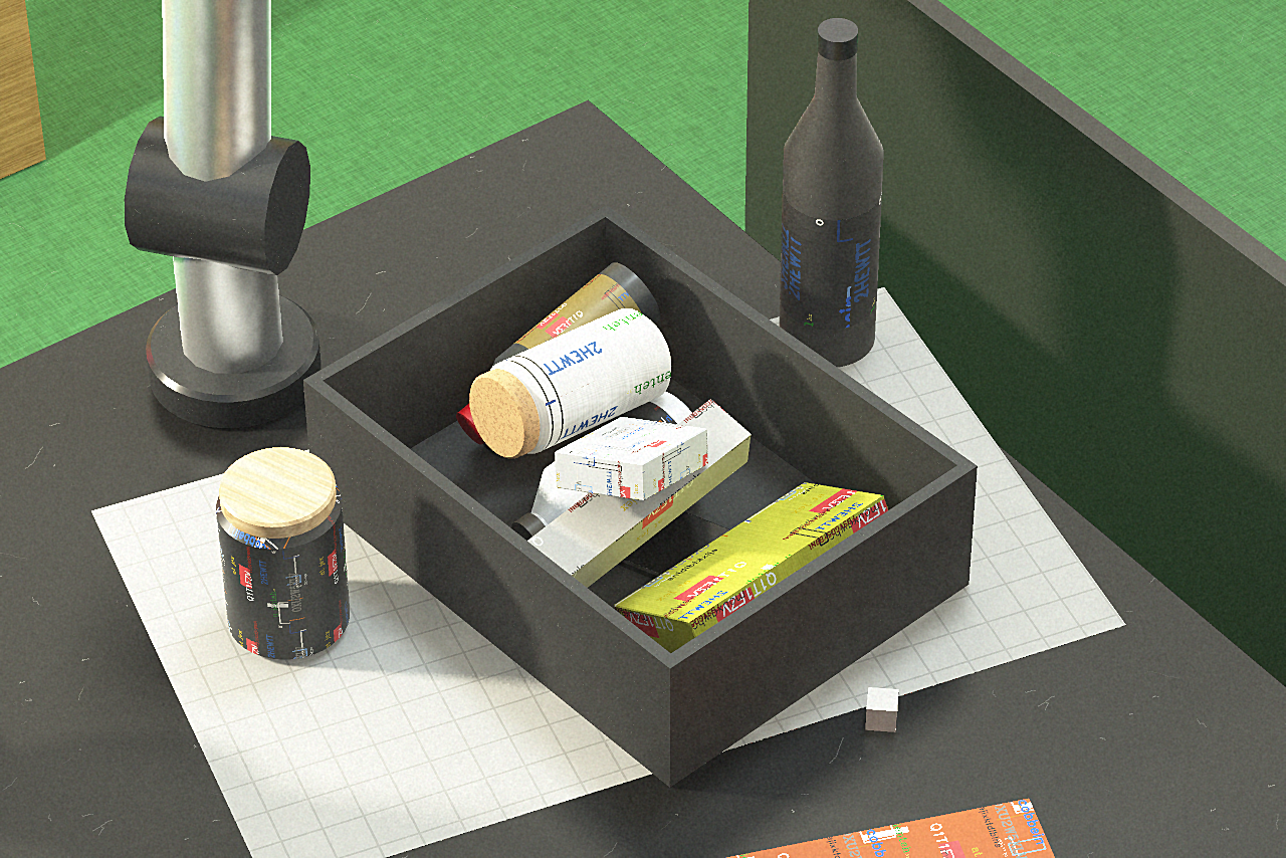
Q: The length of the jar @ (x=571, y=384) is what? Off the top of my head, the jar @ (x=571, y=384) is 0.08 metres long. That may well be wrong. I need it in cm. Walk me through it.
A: Distance ≈ 296.0 cm
Opposite edges: (475, 426), (665, 342)
Size in the image = √((665 - 475)² + (426 - 342)²) = 208 px
Focal length ≈ 4040 px
Actual size = distance · size in the image / focal length = 296.0 · 208 / 4040 = 15.2 cm
